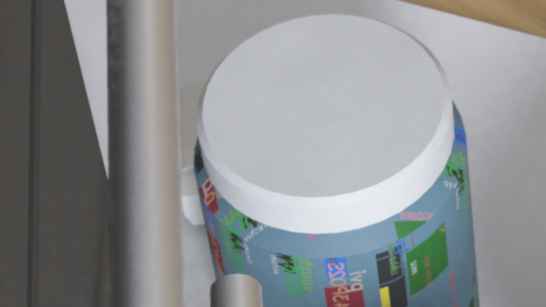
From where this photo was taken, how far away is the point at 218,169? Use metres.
0.721 meters.
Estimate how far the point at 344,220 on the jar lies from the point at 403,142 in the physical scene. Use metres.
0.027 meters.
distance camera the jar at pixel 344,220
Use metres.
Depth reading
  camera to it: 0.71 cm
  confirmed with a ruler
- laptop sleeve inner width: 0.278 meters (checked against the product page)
It looks closer to 0.714 meters, so I'd double-check that 0.71 cm.
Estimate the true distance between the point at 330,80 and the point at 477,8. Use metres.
0.18 meters.
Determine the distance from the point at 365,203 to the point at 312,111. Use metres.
0.034 meters.
